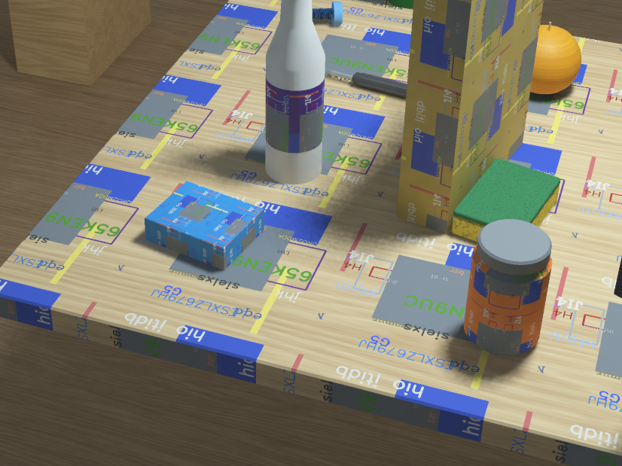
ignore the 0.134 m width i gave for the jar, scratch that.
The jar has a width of 0.065 m.
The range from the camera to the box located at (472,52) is 1.103 m.
